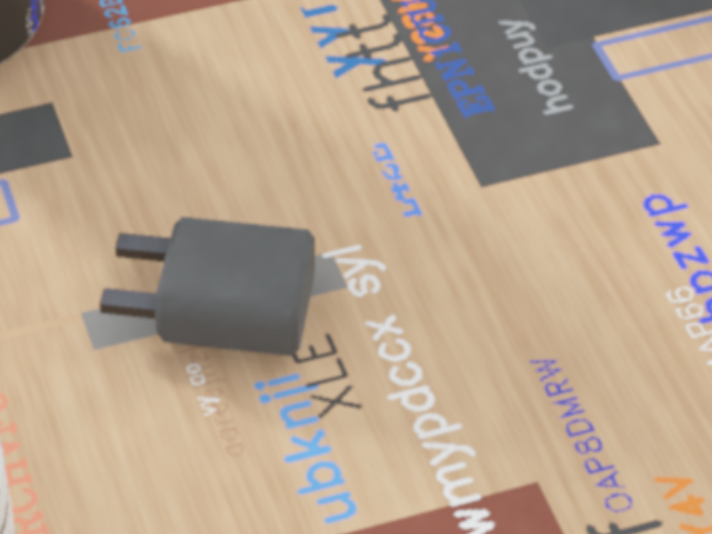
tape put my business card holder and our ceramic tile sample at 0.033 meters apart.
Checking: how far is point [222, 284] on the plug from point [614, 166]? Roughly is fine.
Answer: My estimate is 0.14 meters.
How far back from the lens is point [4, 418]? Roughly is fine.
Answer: It's roughly 0.65 meters from the lens.
